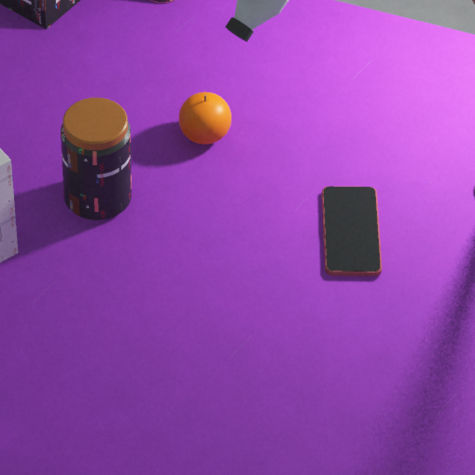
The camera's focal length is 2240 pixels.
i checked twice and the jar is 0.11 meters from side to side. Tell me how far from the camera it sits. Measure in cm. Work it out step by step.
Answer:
Physical size ≈ 11.0 cm (from the question)
Opposite edges: (61, 159), (130, 157)
Size in pixels = √((130 − 61)² + (159 − 157)²) = 69 px
Distance = focal length × physical size / size in pixels = 2240 × 11.0 / 69 = 357.1 cm
